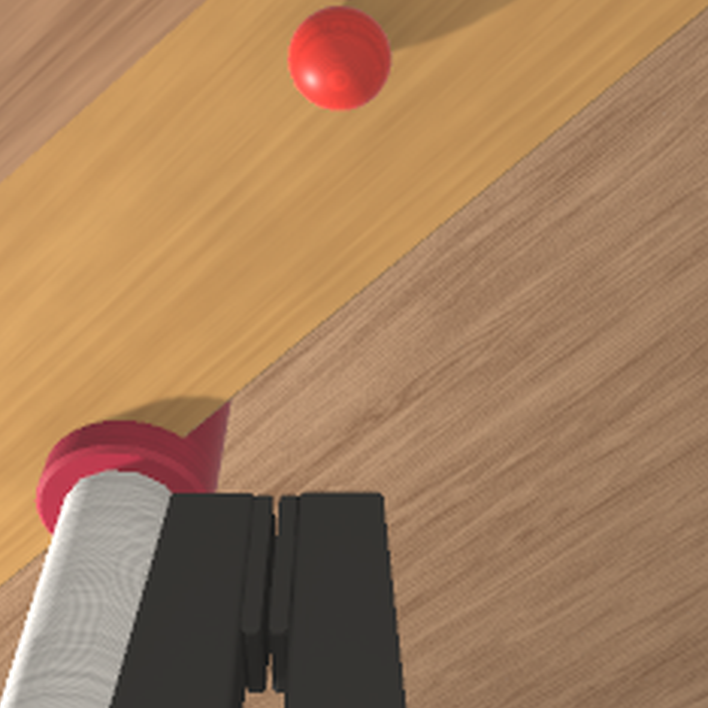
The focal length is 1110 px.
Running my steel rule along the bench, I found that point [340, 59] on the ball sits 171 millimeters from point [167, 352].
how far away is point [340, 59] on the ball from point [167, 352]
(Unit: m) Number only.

0.171

